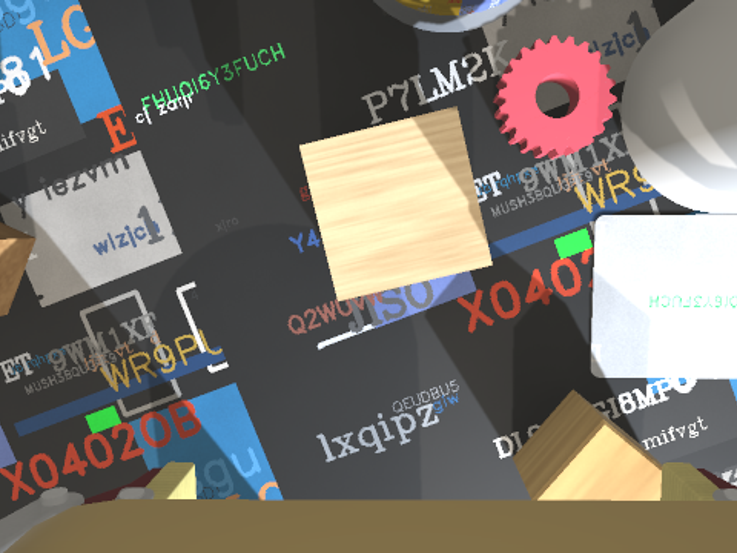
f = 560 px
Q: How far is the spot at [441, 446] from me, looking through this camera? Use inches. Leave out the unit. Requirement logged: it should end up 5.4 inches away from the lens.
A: 7.6
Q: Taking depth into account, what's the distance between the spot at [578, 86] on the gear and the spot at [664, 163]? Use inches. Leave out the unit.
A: 1.3
